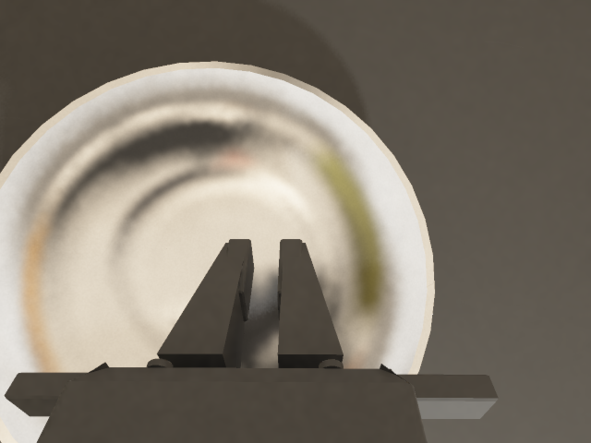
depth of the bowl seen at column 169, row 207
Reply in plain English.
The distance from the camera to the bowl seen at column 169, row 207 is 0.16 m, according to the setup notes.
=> Based on your figure, 0.16 m.
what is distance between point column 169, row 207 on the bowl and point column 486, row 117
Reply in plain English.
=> Straight line: 0.176 m.
